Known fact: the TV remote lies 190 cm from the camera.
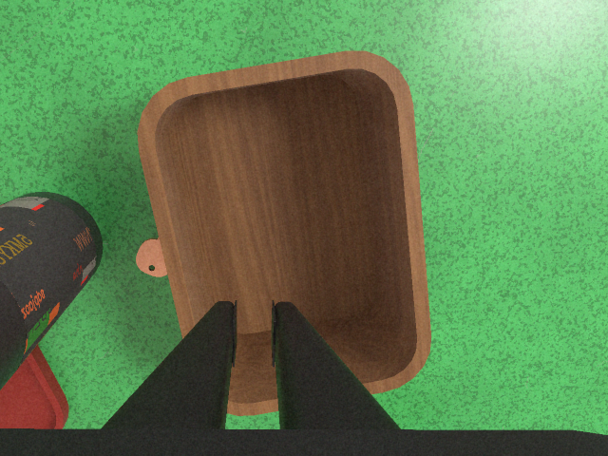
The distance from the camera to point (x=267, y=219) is 30 cm.
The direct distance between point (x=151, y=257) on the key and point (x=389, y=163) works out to 16 cm.
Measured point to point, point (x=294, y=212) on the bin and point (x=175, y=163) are 8 cm apart.
